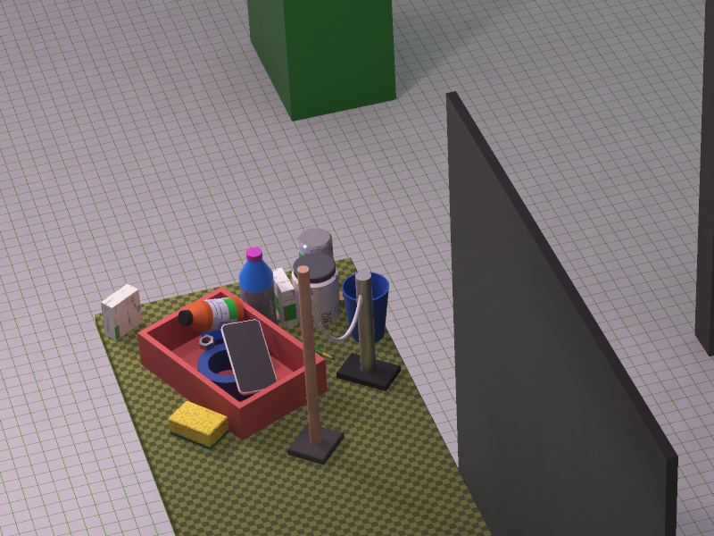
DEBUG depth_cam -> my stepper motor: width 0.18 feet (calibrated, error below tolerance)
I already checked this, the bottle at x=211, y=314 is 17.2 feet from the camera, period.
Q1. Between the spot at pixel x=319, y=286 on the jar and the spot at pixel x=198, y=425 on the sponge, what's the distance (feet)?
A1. 1.3 feet

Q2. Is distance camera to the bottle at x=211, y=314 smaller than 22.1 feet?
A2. yes

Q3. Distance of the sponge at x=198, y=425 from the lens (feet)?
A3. 16.7 feet

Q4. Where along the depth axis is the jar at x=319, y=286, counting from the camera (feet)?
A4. 17.4 feet

